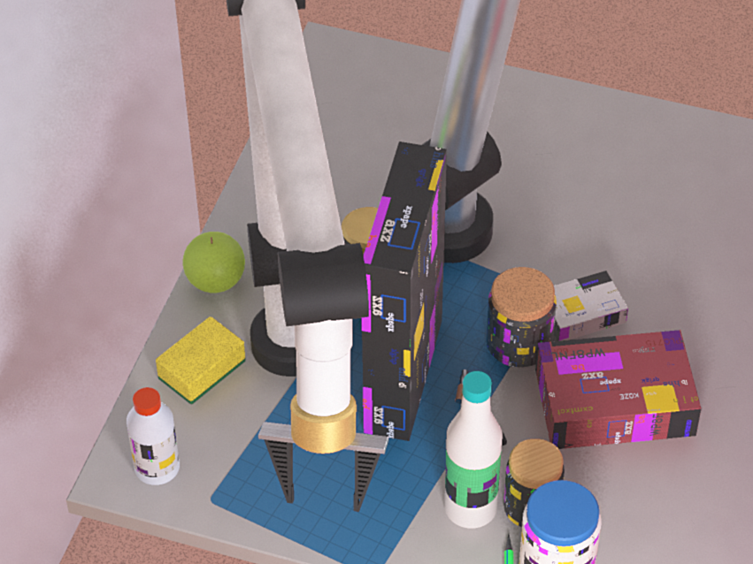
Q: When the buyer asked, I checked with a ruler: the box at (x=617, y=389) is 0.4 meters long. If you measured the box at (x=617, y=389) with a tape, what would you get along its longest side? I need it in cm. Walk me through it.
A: Actual size = 40.0 cm (as stated)
No estimate is needed, so the answer is 40.0 cm.
